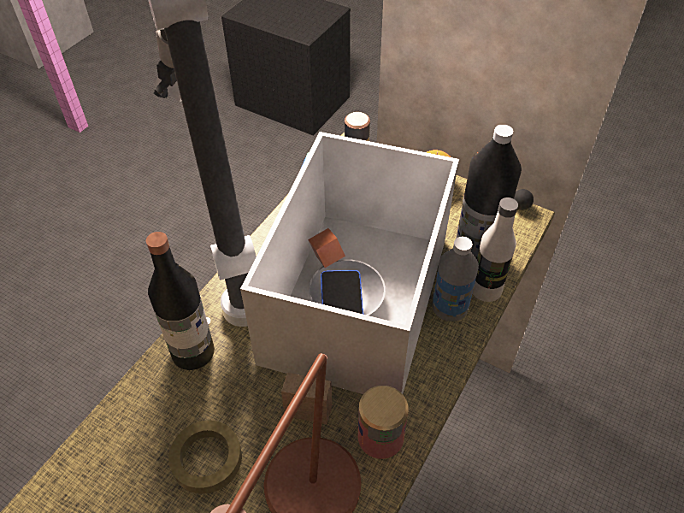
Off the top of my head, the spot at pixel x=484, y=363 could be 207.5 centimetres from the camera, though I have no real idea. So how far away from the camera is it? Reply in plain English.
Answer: Somewhere near 226.4 centimetres.
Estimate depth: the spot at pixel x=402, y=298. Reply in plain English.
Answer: Its depth is about 126.2 centimetres.
